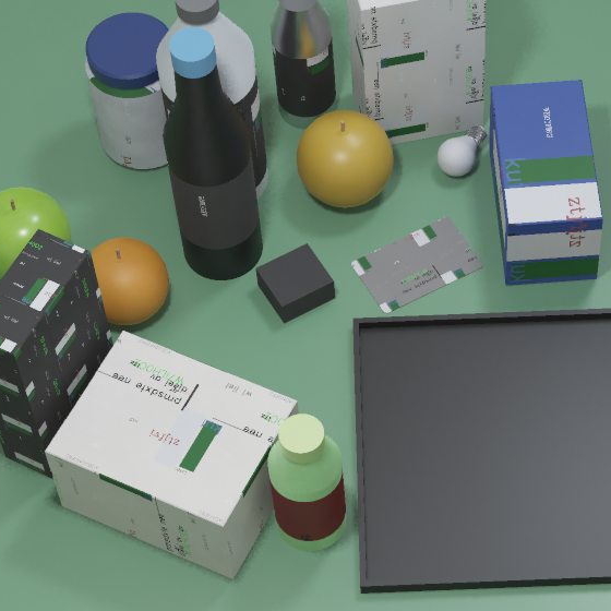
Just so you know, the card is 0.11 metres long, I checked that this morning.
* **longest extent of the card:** 0.11 metres
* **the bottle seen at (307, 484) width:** 0.06 metres
